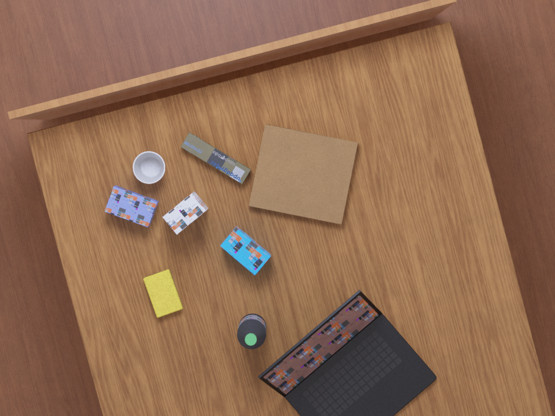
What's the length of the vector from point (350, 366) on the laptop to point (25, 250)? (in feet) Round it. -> About 4 ft
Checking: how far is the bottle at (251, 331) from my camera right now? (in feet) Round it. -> About 17 ft
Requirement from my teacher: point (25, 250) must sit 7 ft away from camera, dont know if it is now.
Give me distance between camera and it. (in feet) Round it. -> About 20 ft
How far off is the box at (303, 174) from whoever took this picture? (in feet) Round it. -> About 17 ft
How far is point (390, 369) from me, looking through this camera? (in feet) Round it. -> About 17 ft
